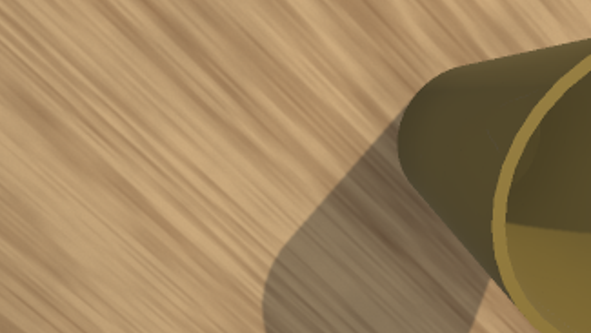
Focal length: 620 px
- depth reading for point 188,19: 24 cm
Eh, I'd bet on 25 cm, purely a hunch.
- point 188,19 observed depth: 24 cm
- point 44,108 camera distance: 23 cm
